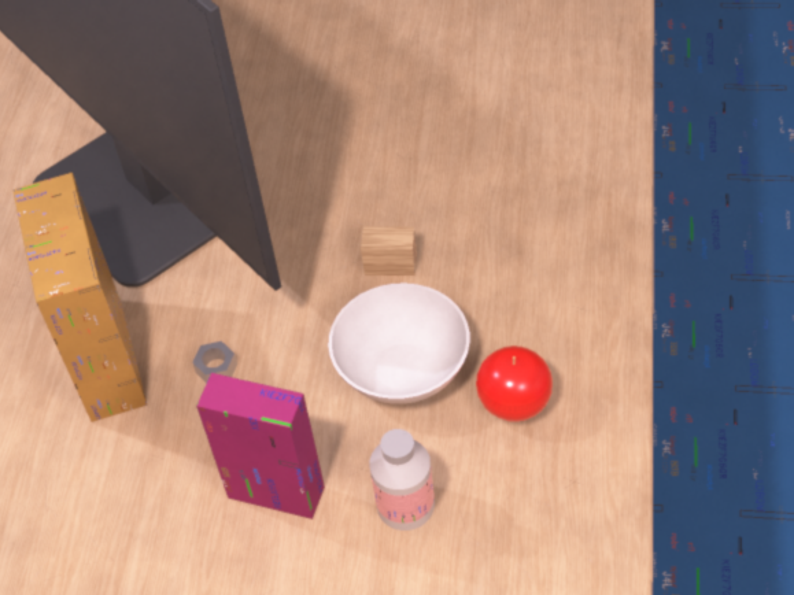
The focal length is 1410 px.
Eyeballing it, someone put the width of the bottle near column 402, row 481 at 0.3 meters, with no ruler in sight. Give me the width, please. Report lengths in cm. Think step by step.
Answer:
Distance ≈ 128.2 cm
Edges: (374, 484), (430, 474)
Size in the image = sqrt((430 - 374)^2 + (484 - 474)^2) = 57 px
True size = distance * size in the image / focal length = 128.2 * 57 / 1410 = 5.2 cm
